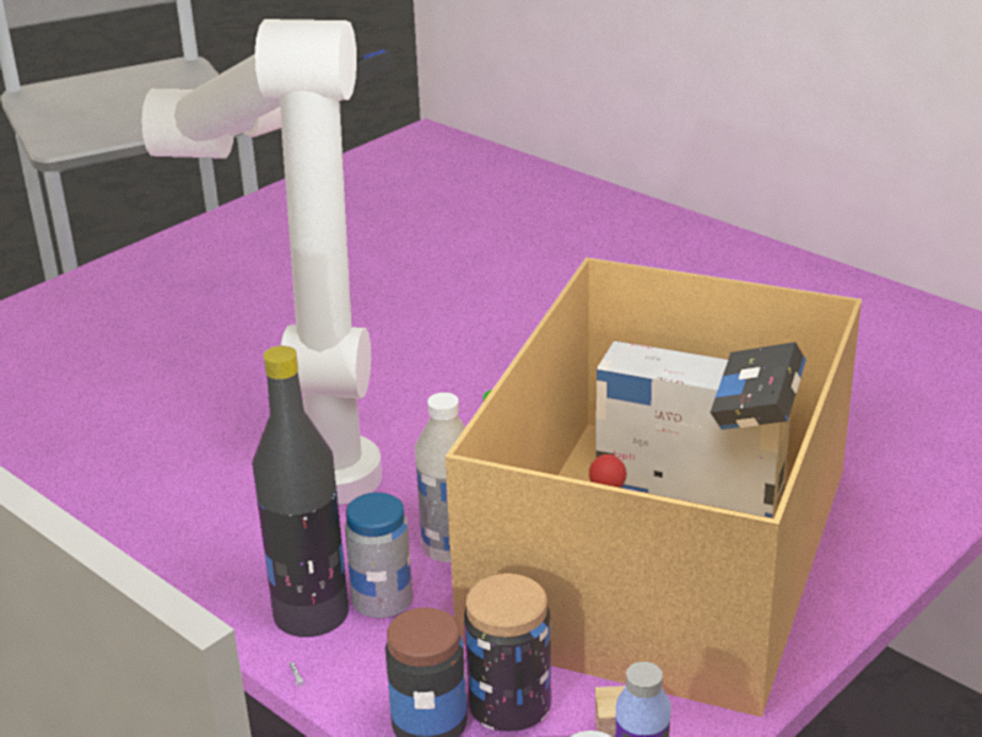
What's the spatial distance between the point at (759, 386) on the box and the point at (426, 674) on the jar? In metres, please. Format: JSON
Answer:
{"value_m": 0.46}
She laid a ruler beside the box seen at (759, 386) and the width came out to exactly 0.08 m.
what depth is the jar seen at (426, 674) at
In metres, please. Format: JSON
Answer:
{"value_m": 1.26}
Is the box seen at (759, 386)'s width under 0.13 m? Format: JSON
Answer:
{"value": true}
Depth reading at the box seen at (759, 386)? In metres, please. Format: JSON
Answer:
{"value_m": 1.47}
